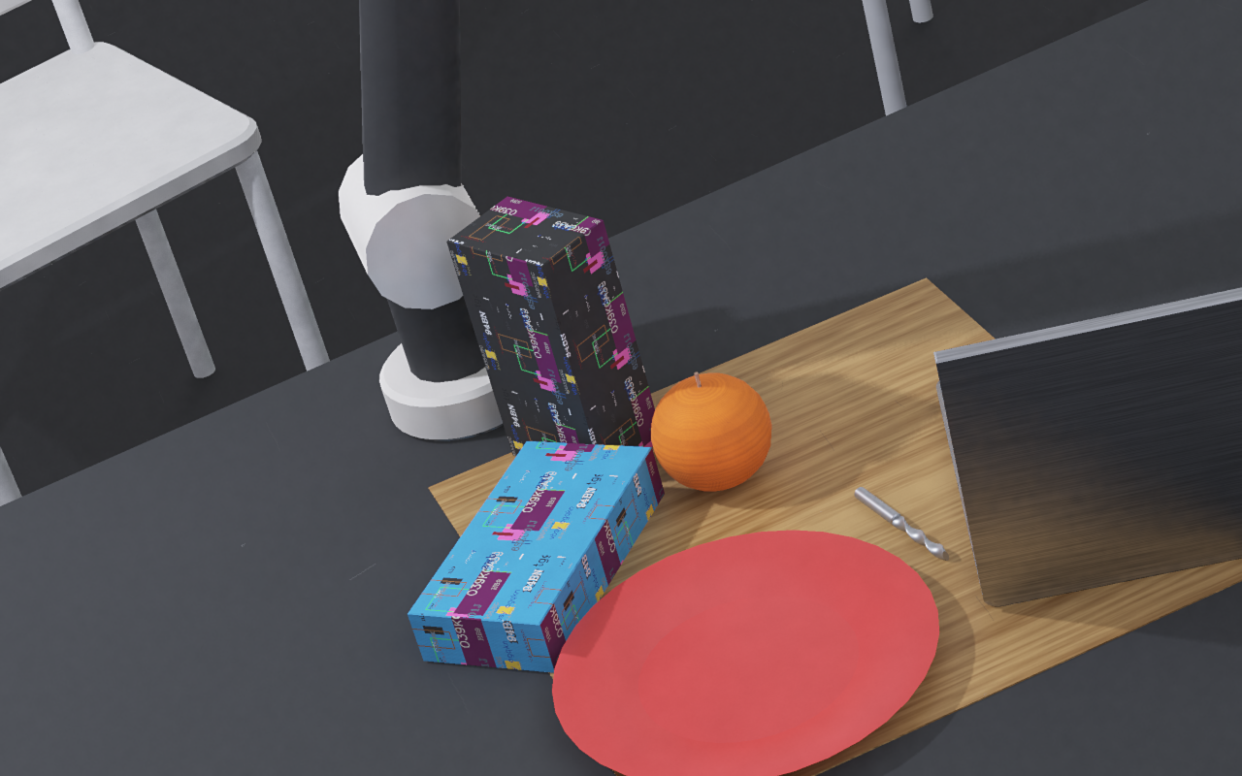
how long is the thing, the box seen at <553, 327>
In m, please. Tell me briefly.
Somewhere around 0.16 meters.
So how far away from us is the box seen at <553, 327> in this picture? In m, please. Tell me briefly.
I'd estimate 1.71 meters.
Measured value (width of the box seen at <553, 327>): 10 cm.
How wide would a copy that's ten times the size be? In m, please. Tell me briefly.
It works out to 1 meter.
